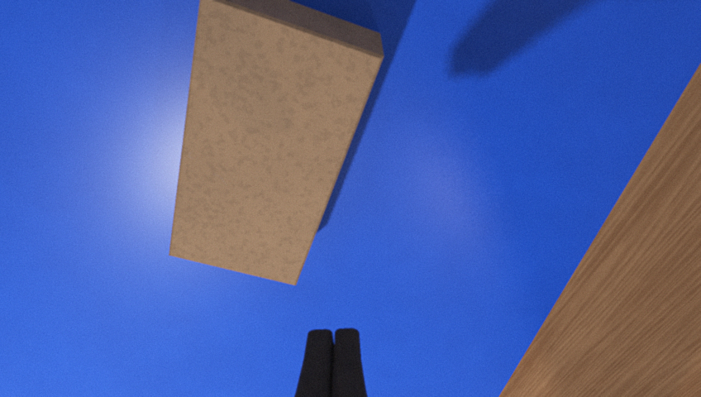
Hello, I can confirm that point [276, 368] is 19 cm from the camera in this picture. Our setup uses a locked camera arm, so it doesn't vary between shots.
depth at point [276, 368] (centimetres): 19
